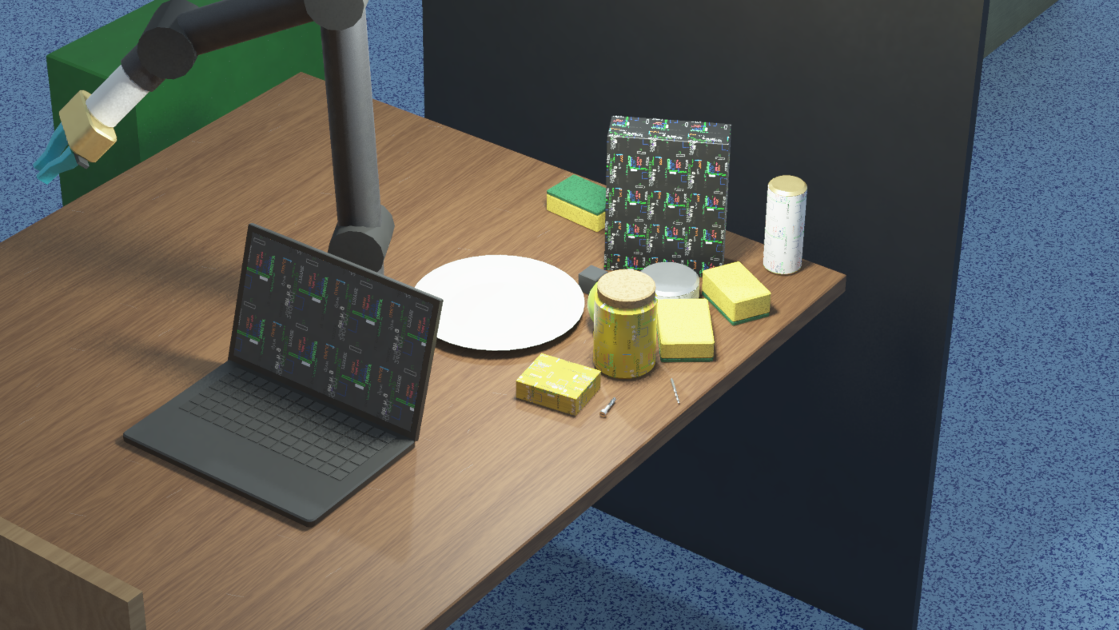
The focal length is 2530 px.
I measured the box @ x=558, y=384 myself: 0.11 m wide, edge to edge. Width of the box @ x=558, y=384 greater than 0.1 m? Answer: Yes
